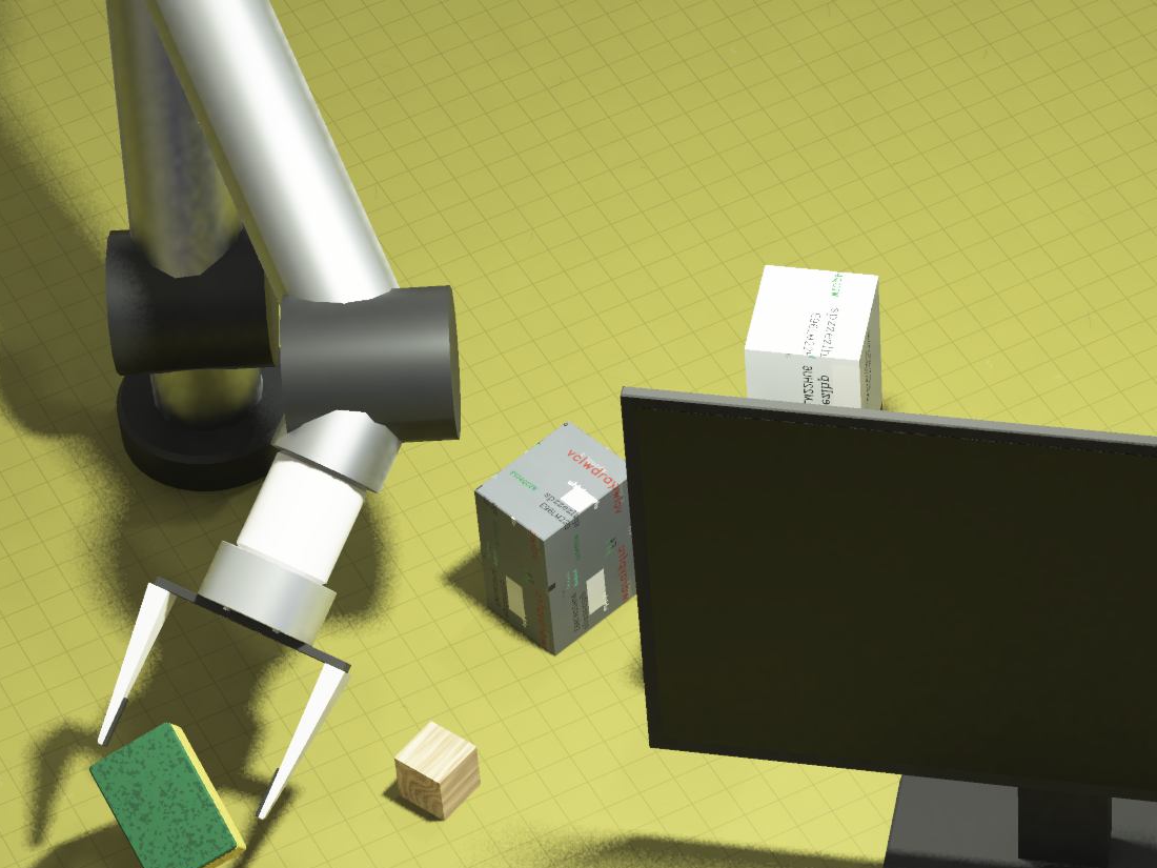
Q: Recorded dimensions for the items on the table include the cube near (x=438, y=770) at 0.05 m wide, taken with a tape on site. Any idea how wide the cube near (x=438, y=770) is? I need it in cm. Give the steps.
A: Actual span = 5.0 cm, as given
Answer: 5.0 cm
